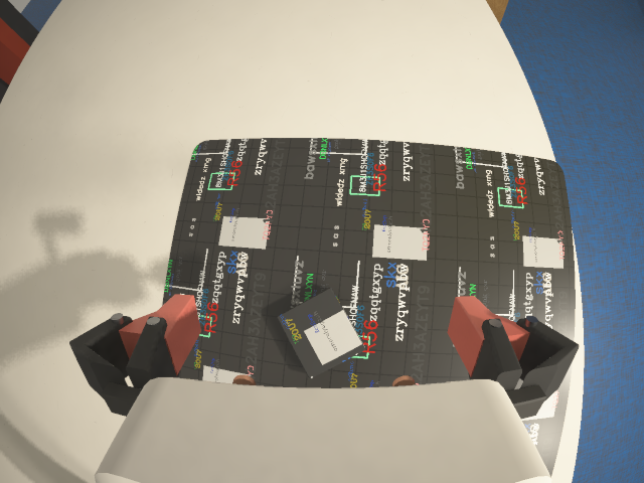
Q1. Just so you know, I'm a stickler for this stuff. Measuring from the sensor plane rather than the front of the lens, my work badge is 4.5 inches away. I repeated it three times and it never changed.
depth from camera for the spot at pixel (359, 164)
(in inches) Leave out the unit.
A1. 12.8

